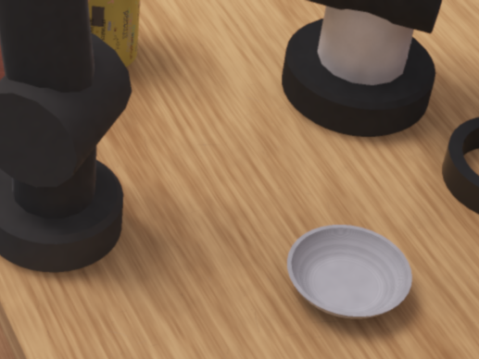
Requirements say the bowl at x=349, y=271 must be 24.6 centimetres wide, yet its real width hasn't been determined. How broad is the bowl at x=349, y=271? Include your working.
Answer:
Depth ≈ 87.9 cm
Opposite edges: (288, 261), (410, 282)
Apparent size = √((410 − 288)² + (282 − 261)²) = 124 px
Focal length ≈ 1300 px
True size = depth × apparent size ÷ focal length = 87.9 × 124 ÷ 1300 = 8.4 cm
